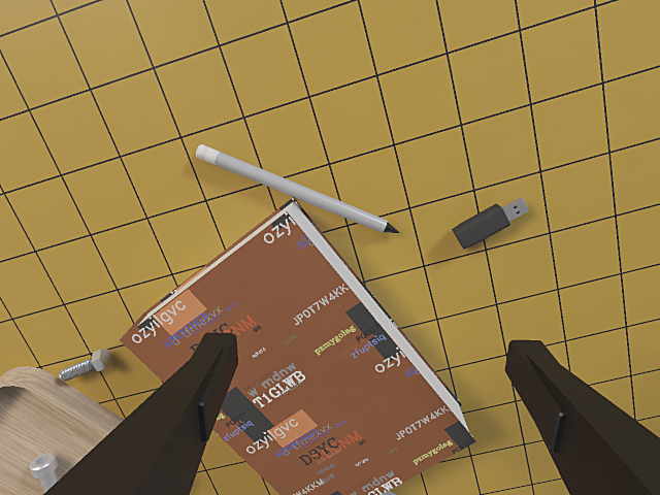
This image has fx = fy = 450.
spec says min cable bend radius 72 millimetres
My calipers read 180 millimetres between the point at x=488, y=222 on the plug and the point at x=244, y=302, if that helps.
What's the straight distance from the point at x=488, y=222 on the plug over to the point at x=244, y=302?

180 millimetres.

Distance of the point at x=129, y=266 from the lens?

349 millimetres.

